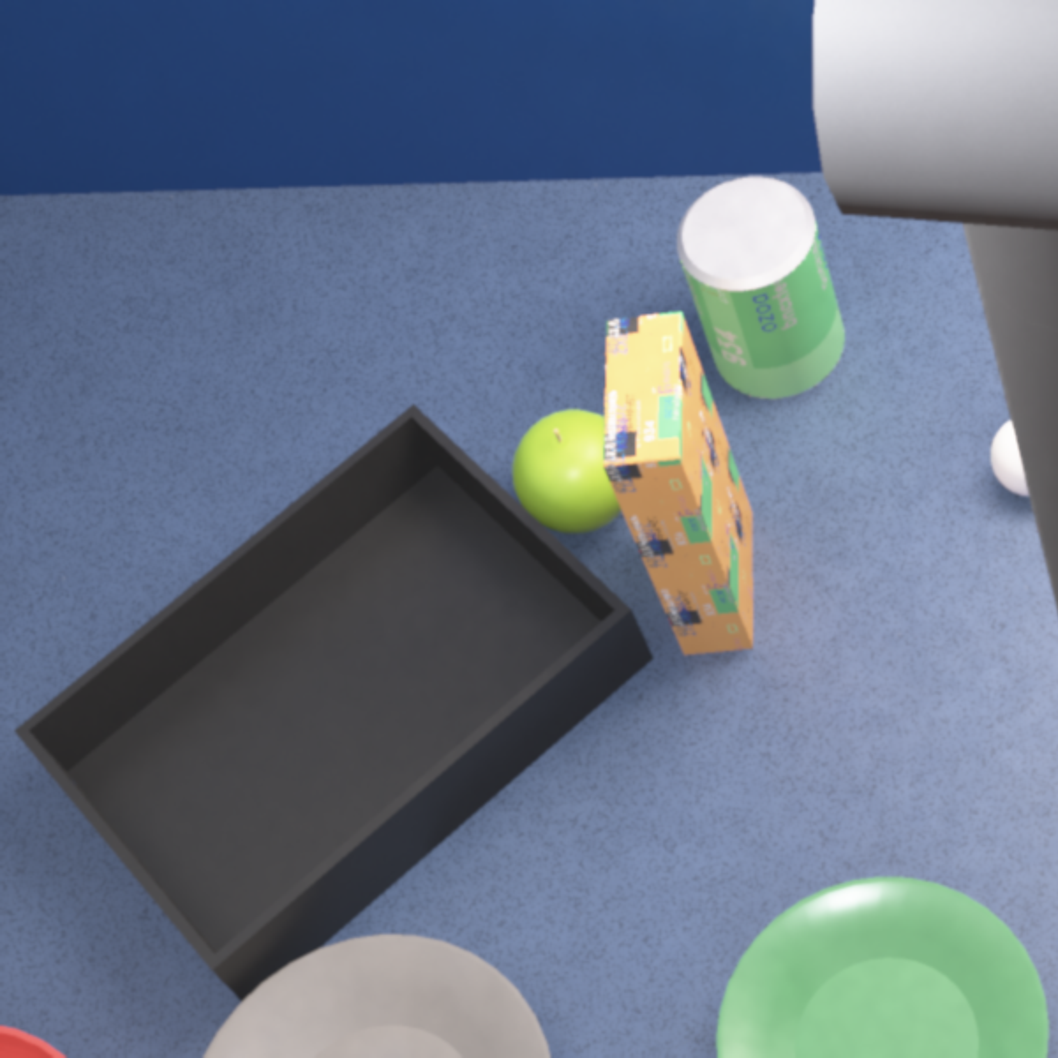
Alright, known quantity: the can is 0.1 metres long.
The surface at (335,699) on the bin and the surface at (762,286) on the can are 0.25 metres apart.
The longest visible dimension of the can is 0.1 metres.
